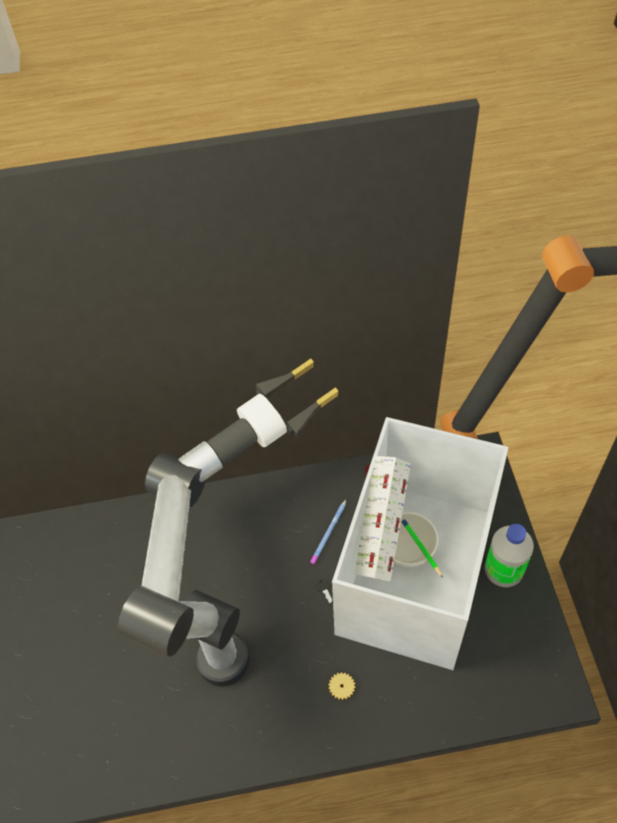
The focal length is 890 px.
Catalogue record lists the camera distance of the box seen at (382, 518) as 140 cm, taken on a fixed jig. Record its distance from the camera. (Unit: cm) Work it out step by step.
Distance = 140.0 cm (as stated)
Answer: 140.0 cm
